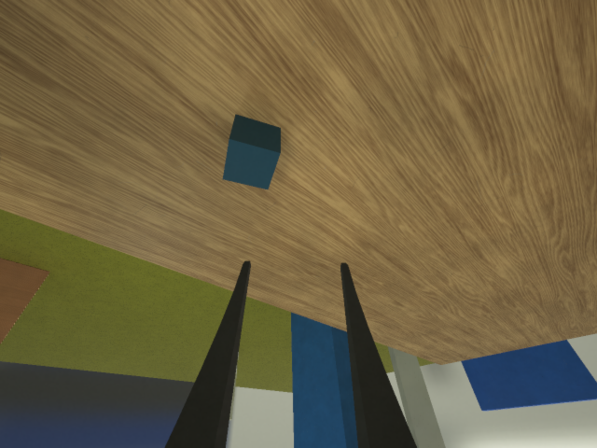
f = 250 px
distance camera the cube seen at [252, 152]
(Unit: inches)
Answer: Looks like 6.3 inches.
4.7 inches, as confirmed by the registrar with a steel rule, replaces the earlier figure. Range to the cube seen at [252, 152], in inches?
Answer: From what you told me, 4.7 inches.
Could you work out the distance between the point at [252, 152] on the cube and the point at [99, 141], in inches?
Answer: Straight line: 3.5 inches.
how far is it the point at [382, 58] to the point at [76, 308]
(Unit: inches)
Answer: 75.8 inches
